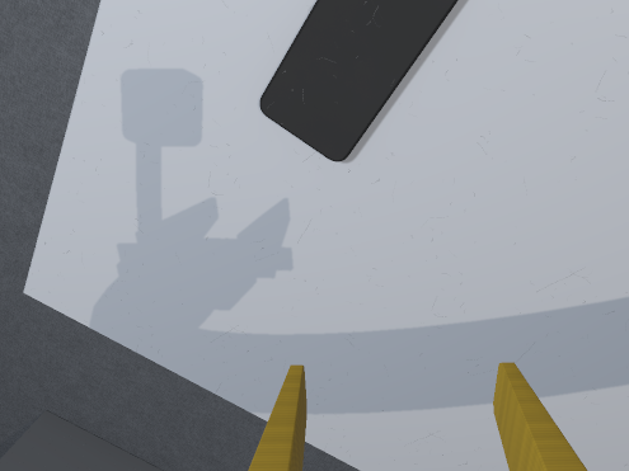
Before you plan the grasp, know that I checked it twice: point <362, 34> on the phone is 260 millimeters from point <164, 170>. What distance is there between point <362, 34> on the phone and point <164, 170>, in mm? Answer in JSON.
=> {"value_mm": 260}
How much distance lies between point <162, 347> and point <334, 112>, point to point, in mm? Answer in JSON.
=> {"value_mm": 391}
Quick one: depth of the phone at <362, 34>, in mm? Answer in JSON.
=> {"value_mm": 448}
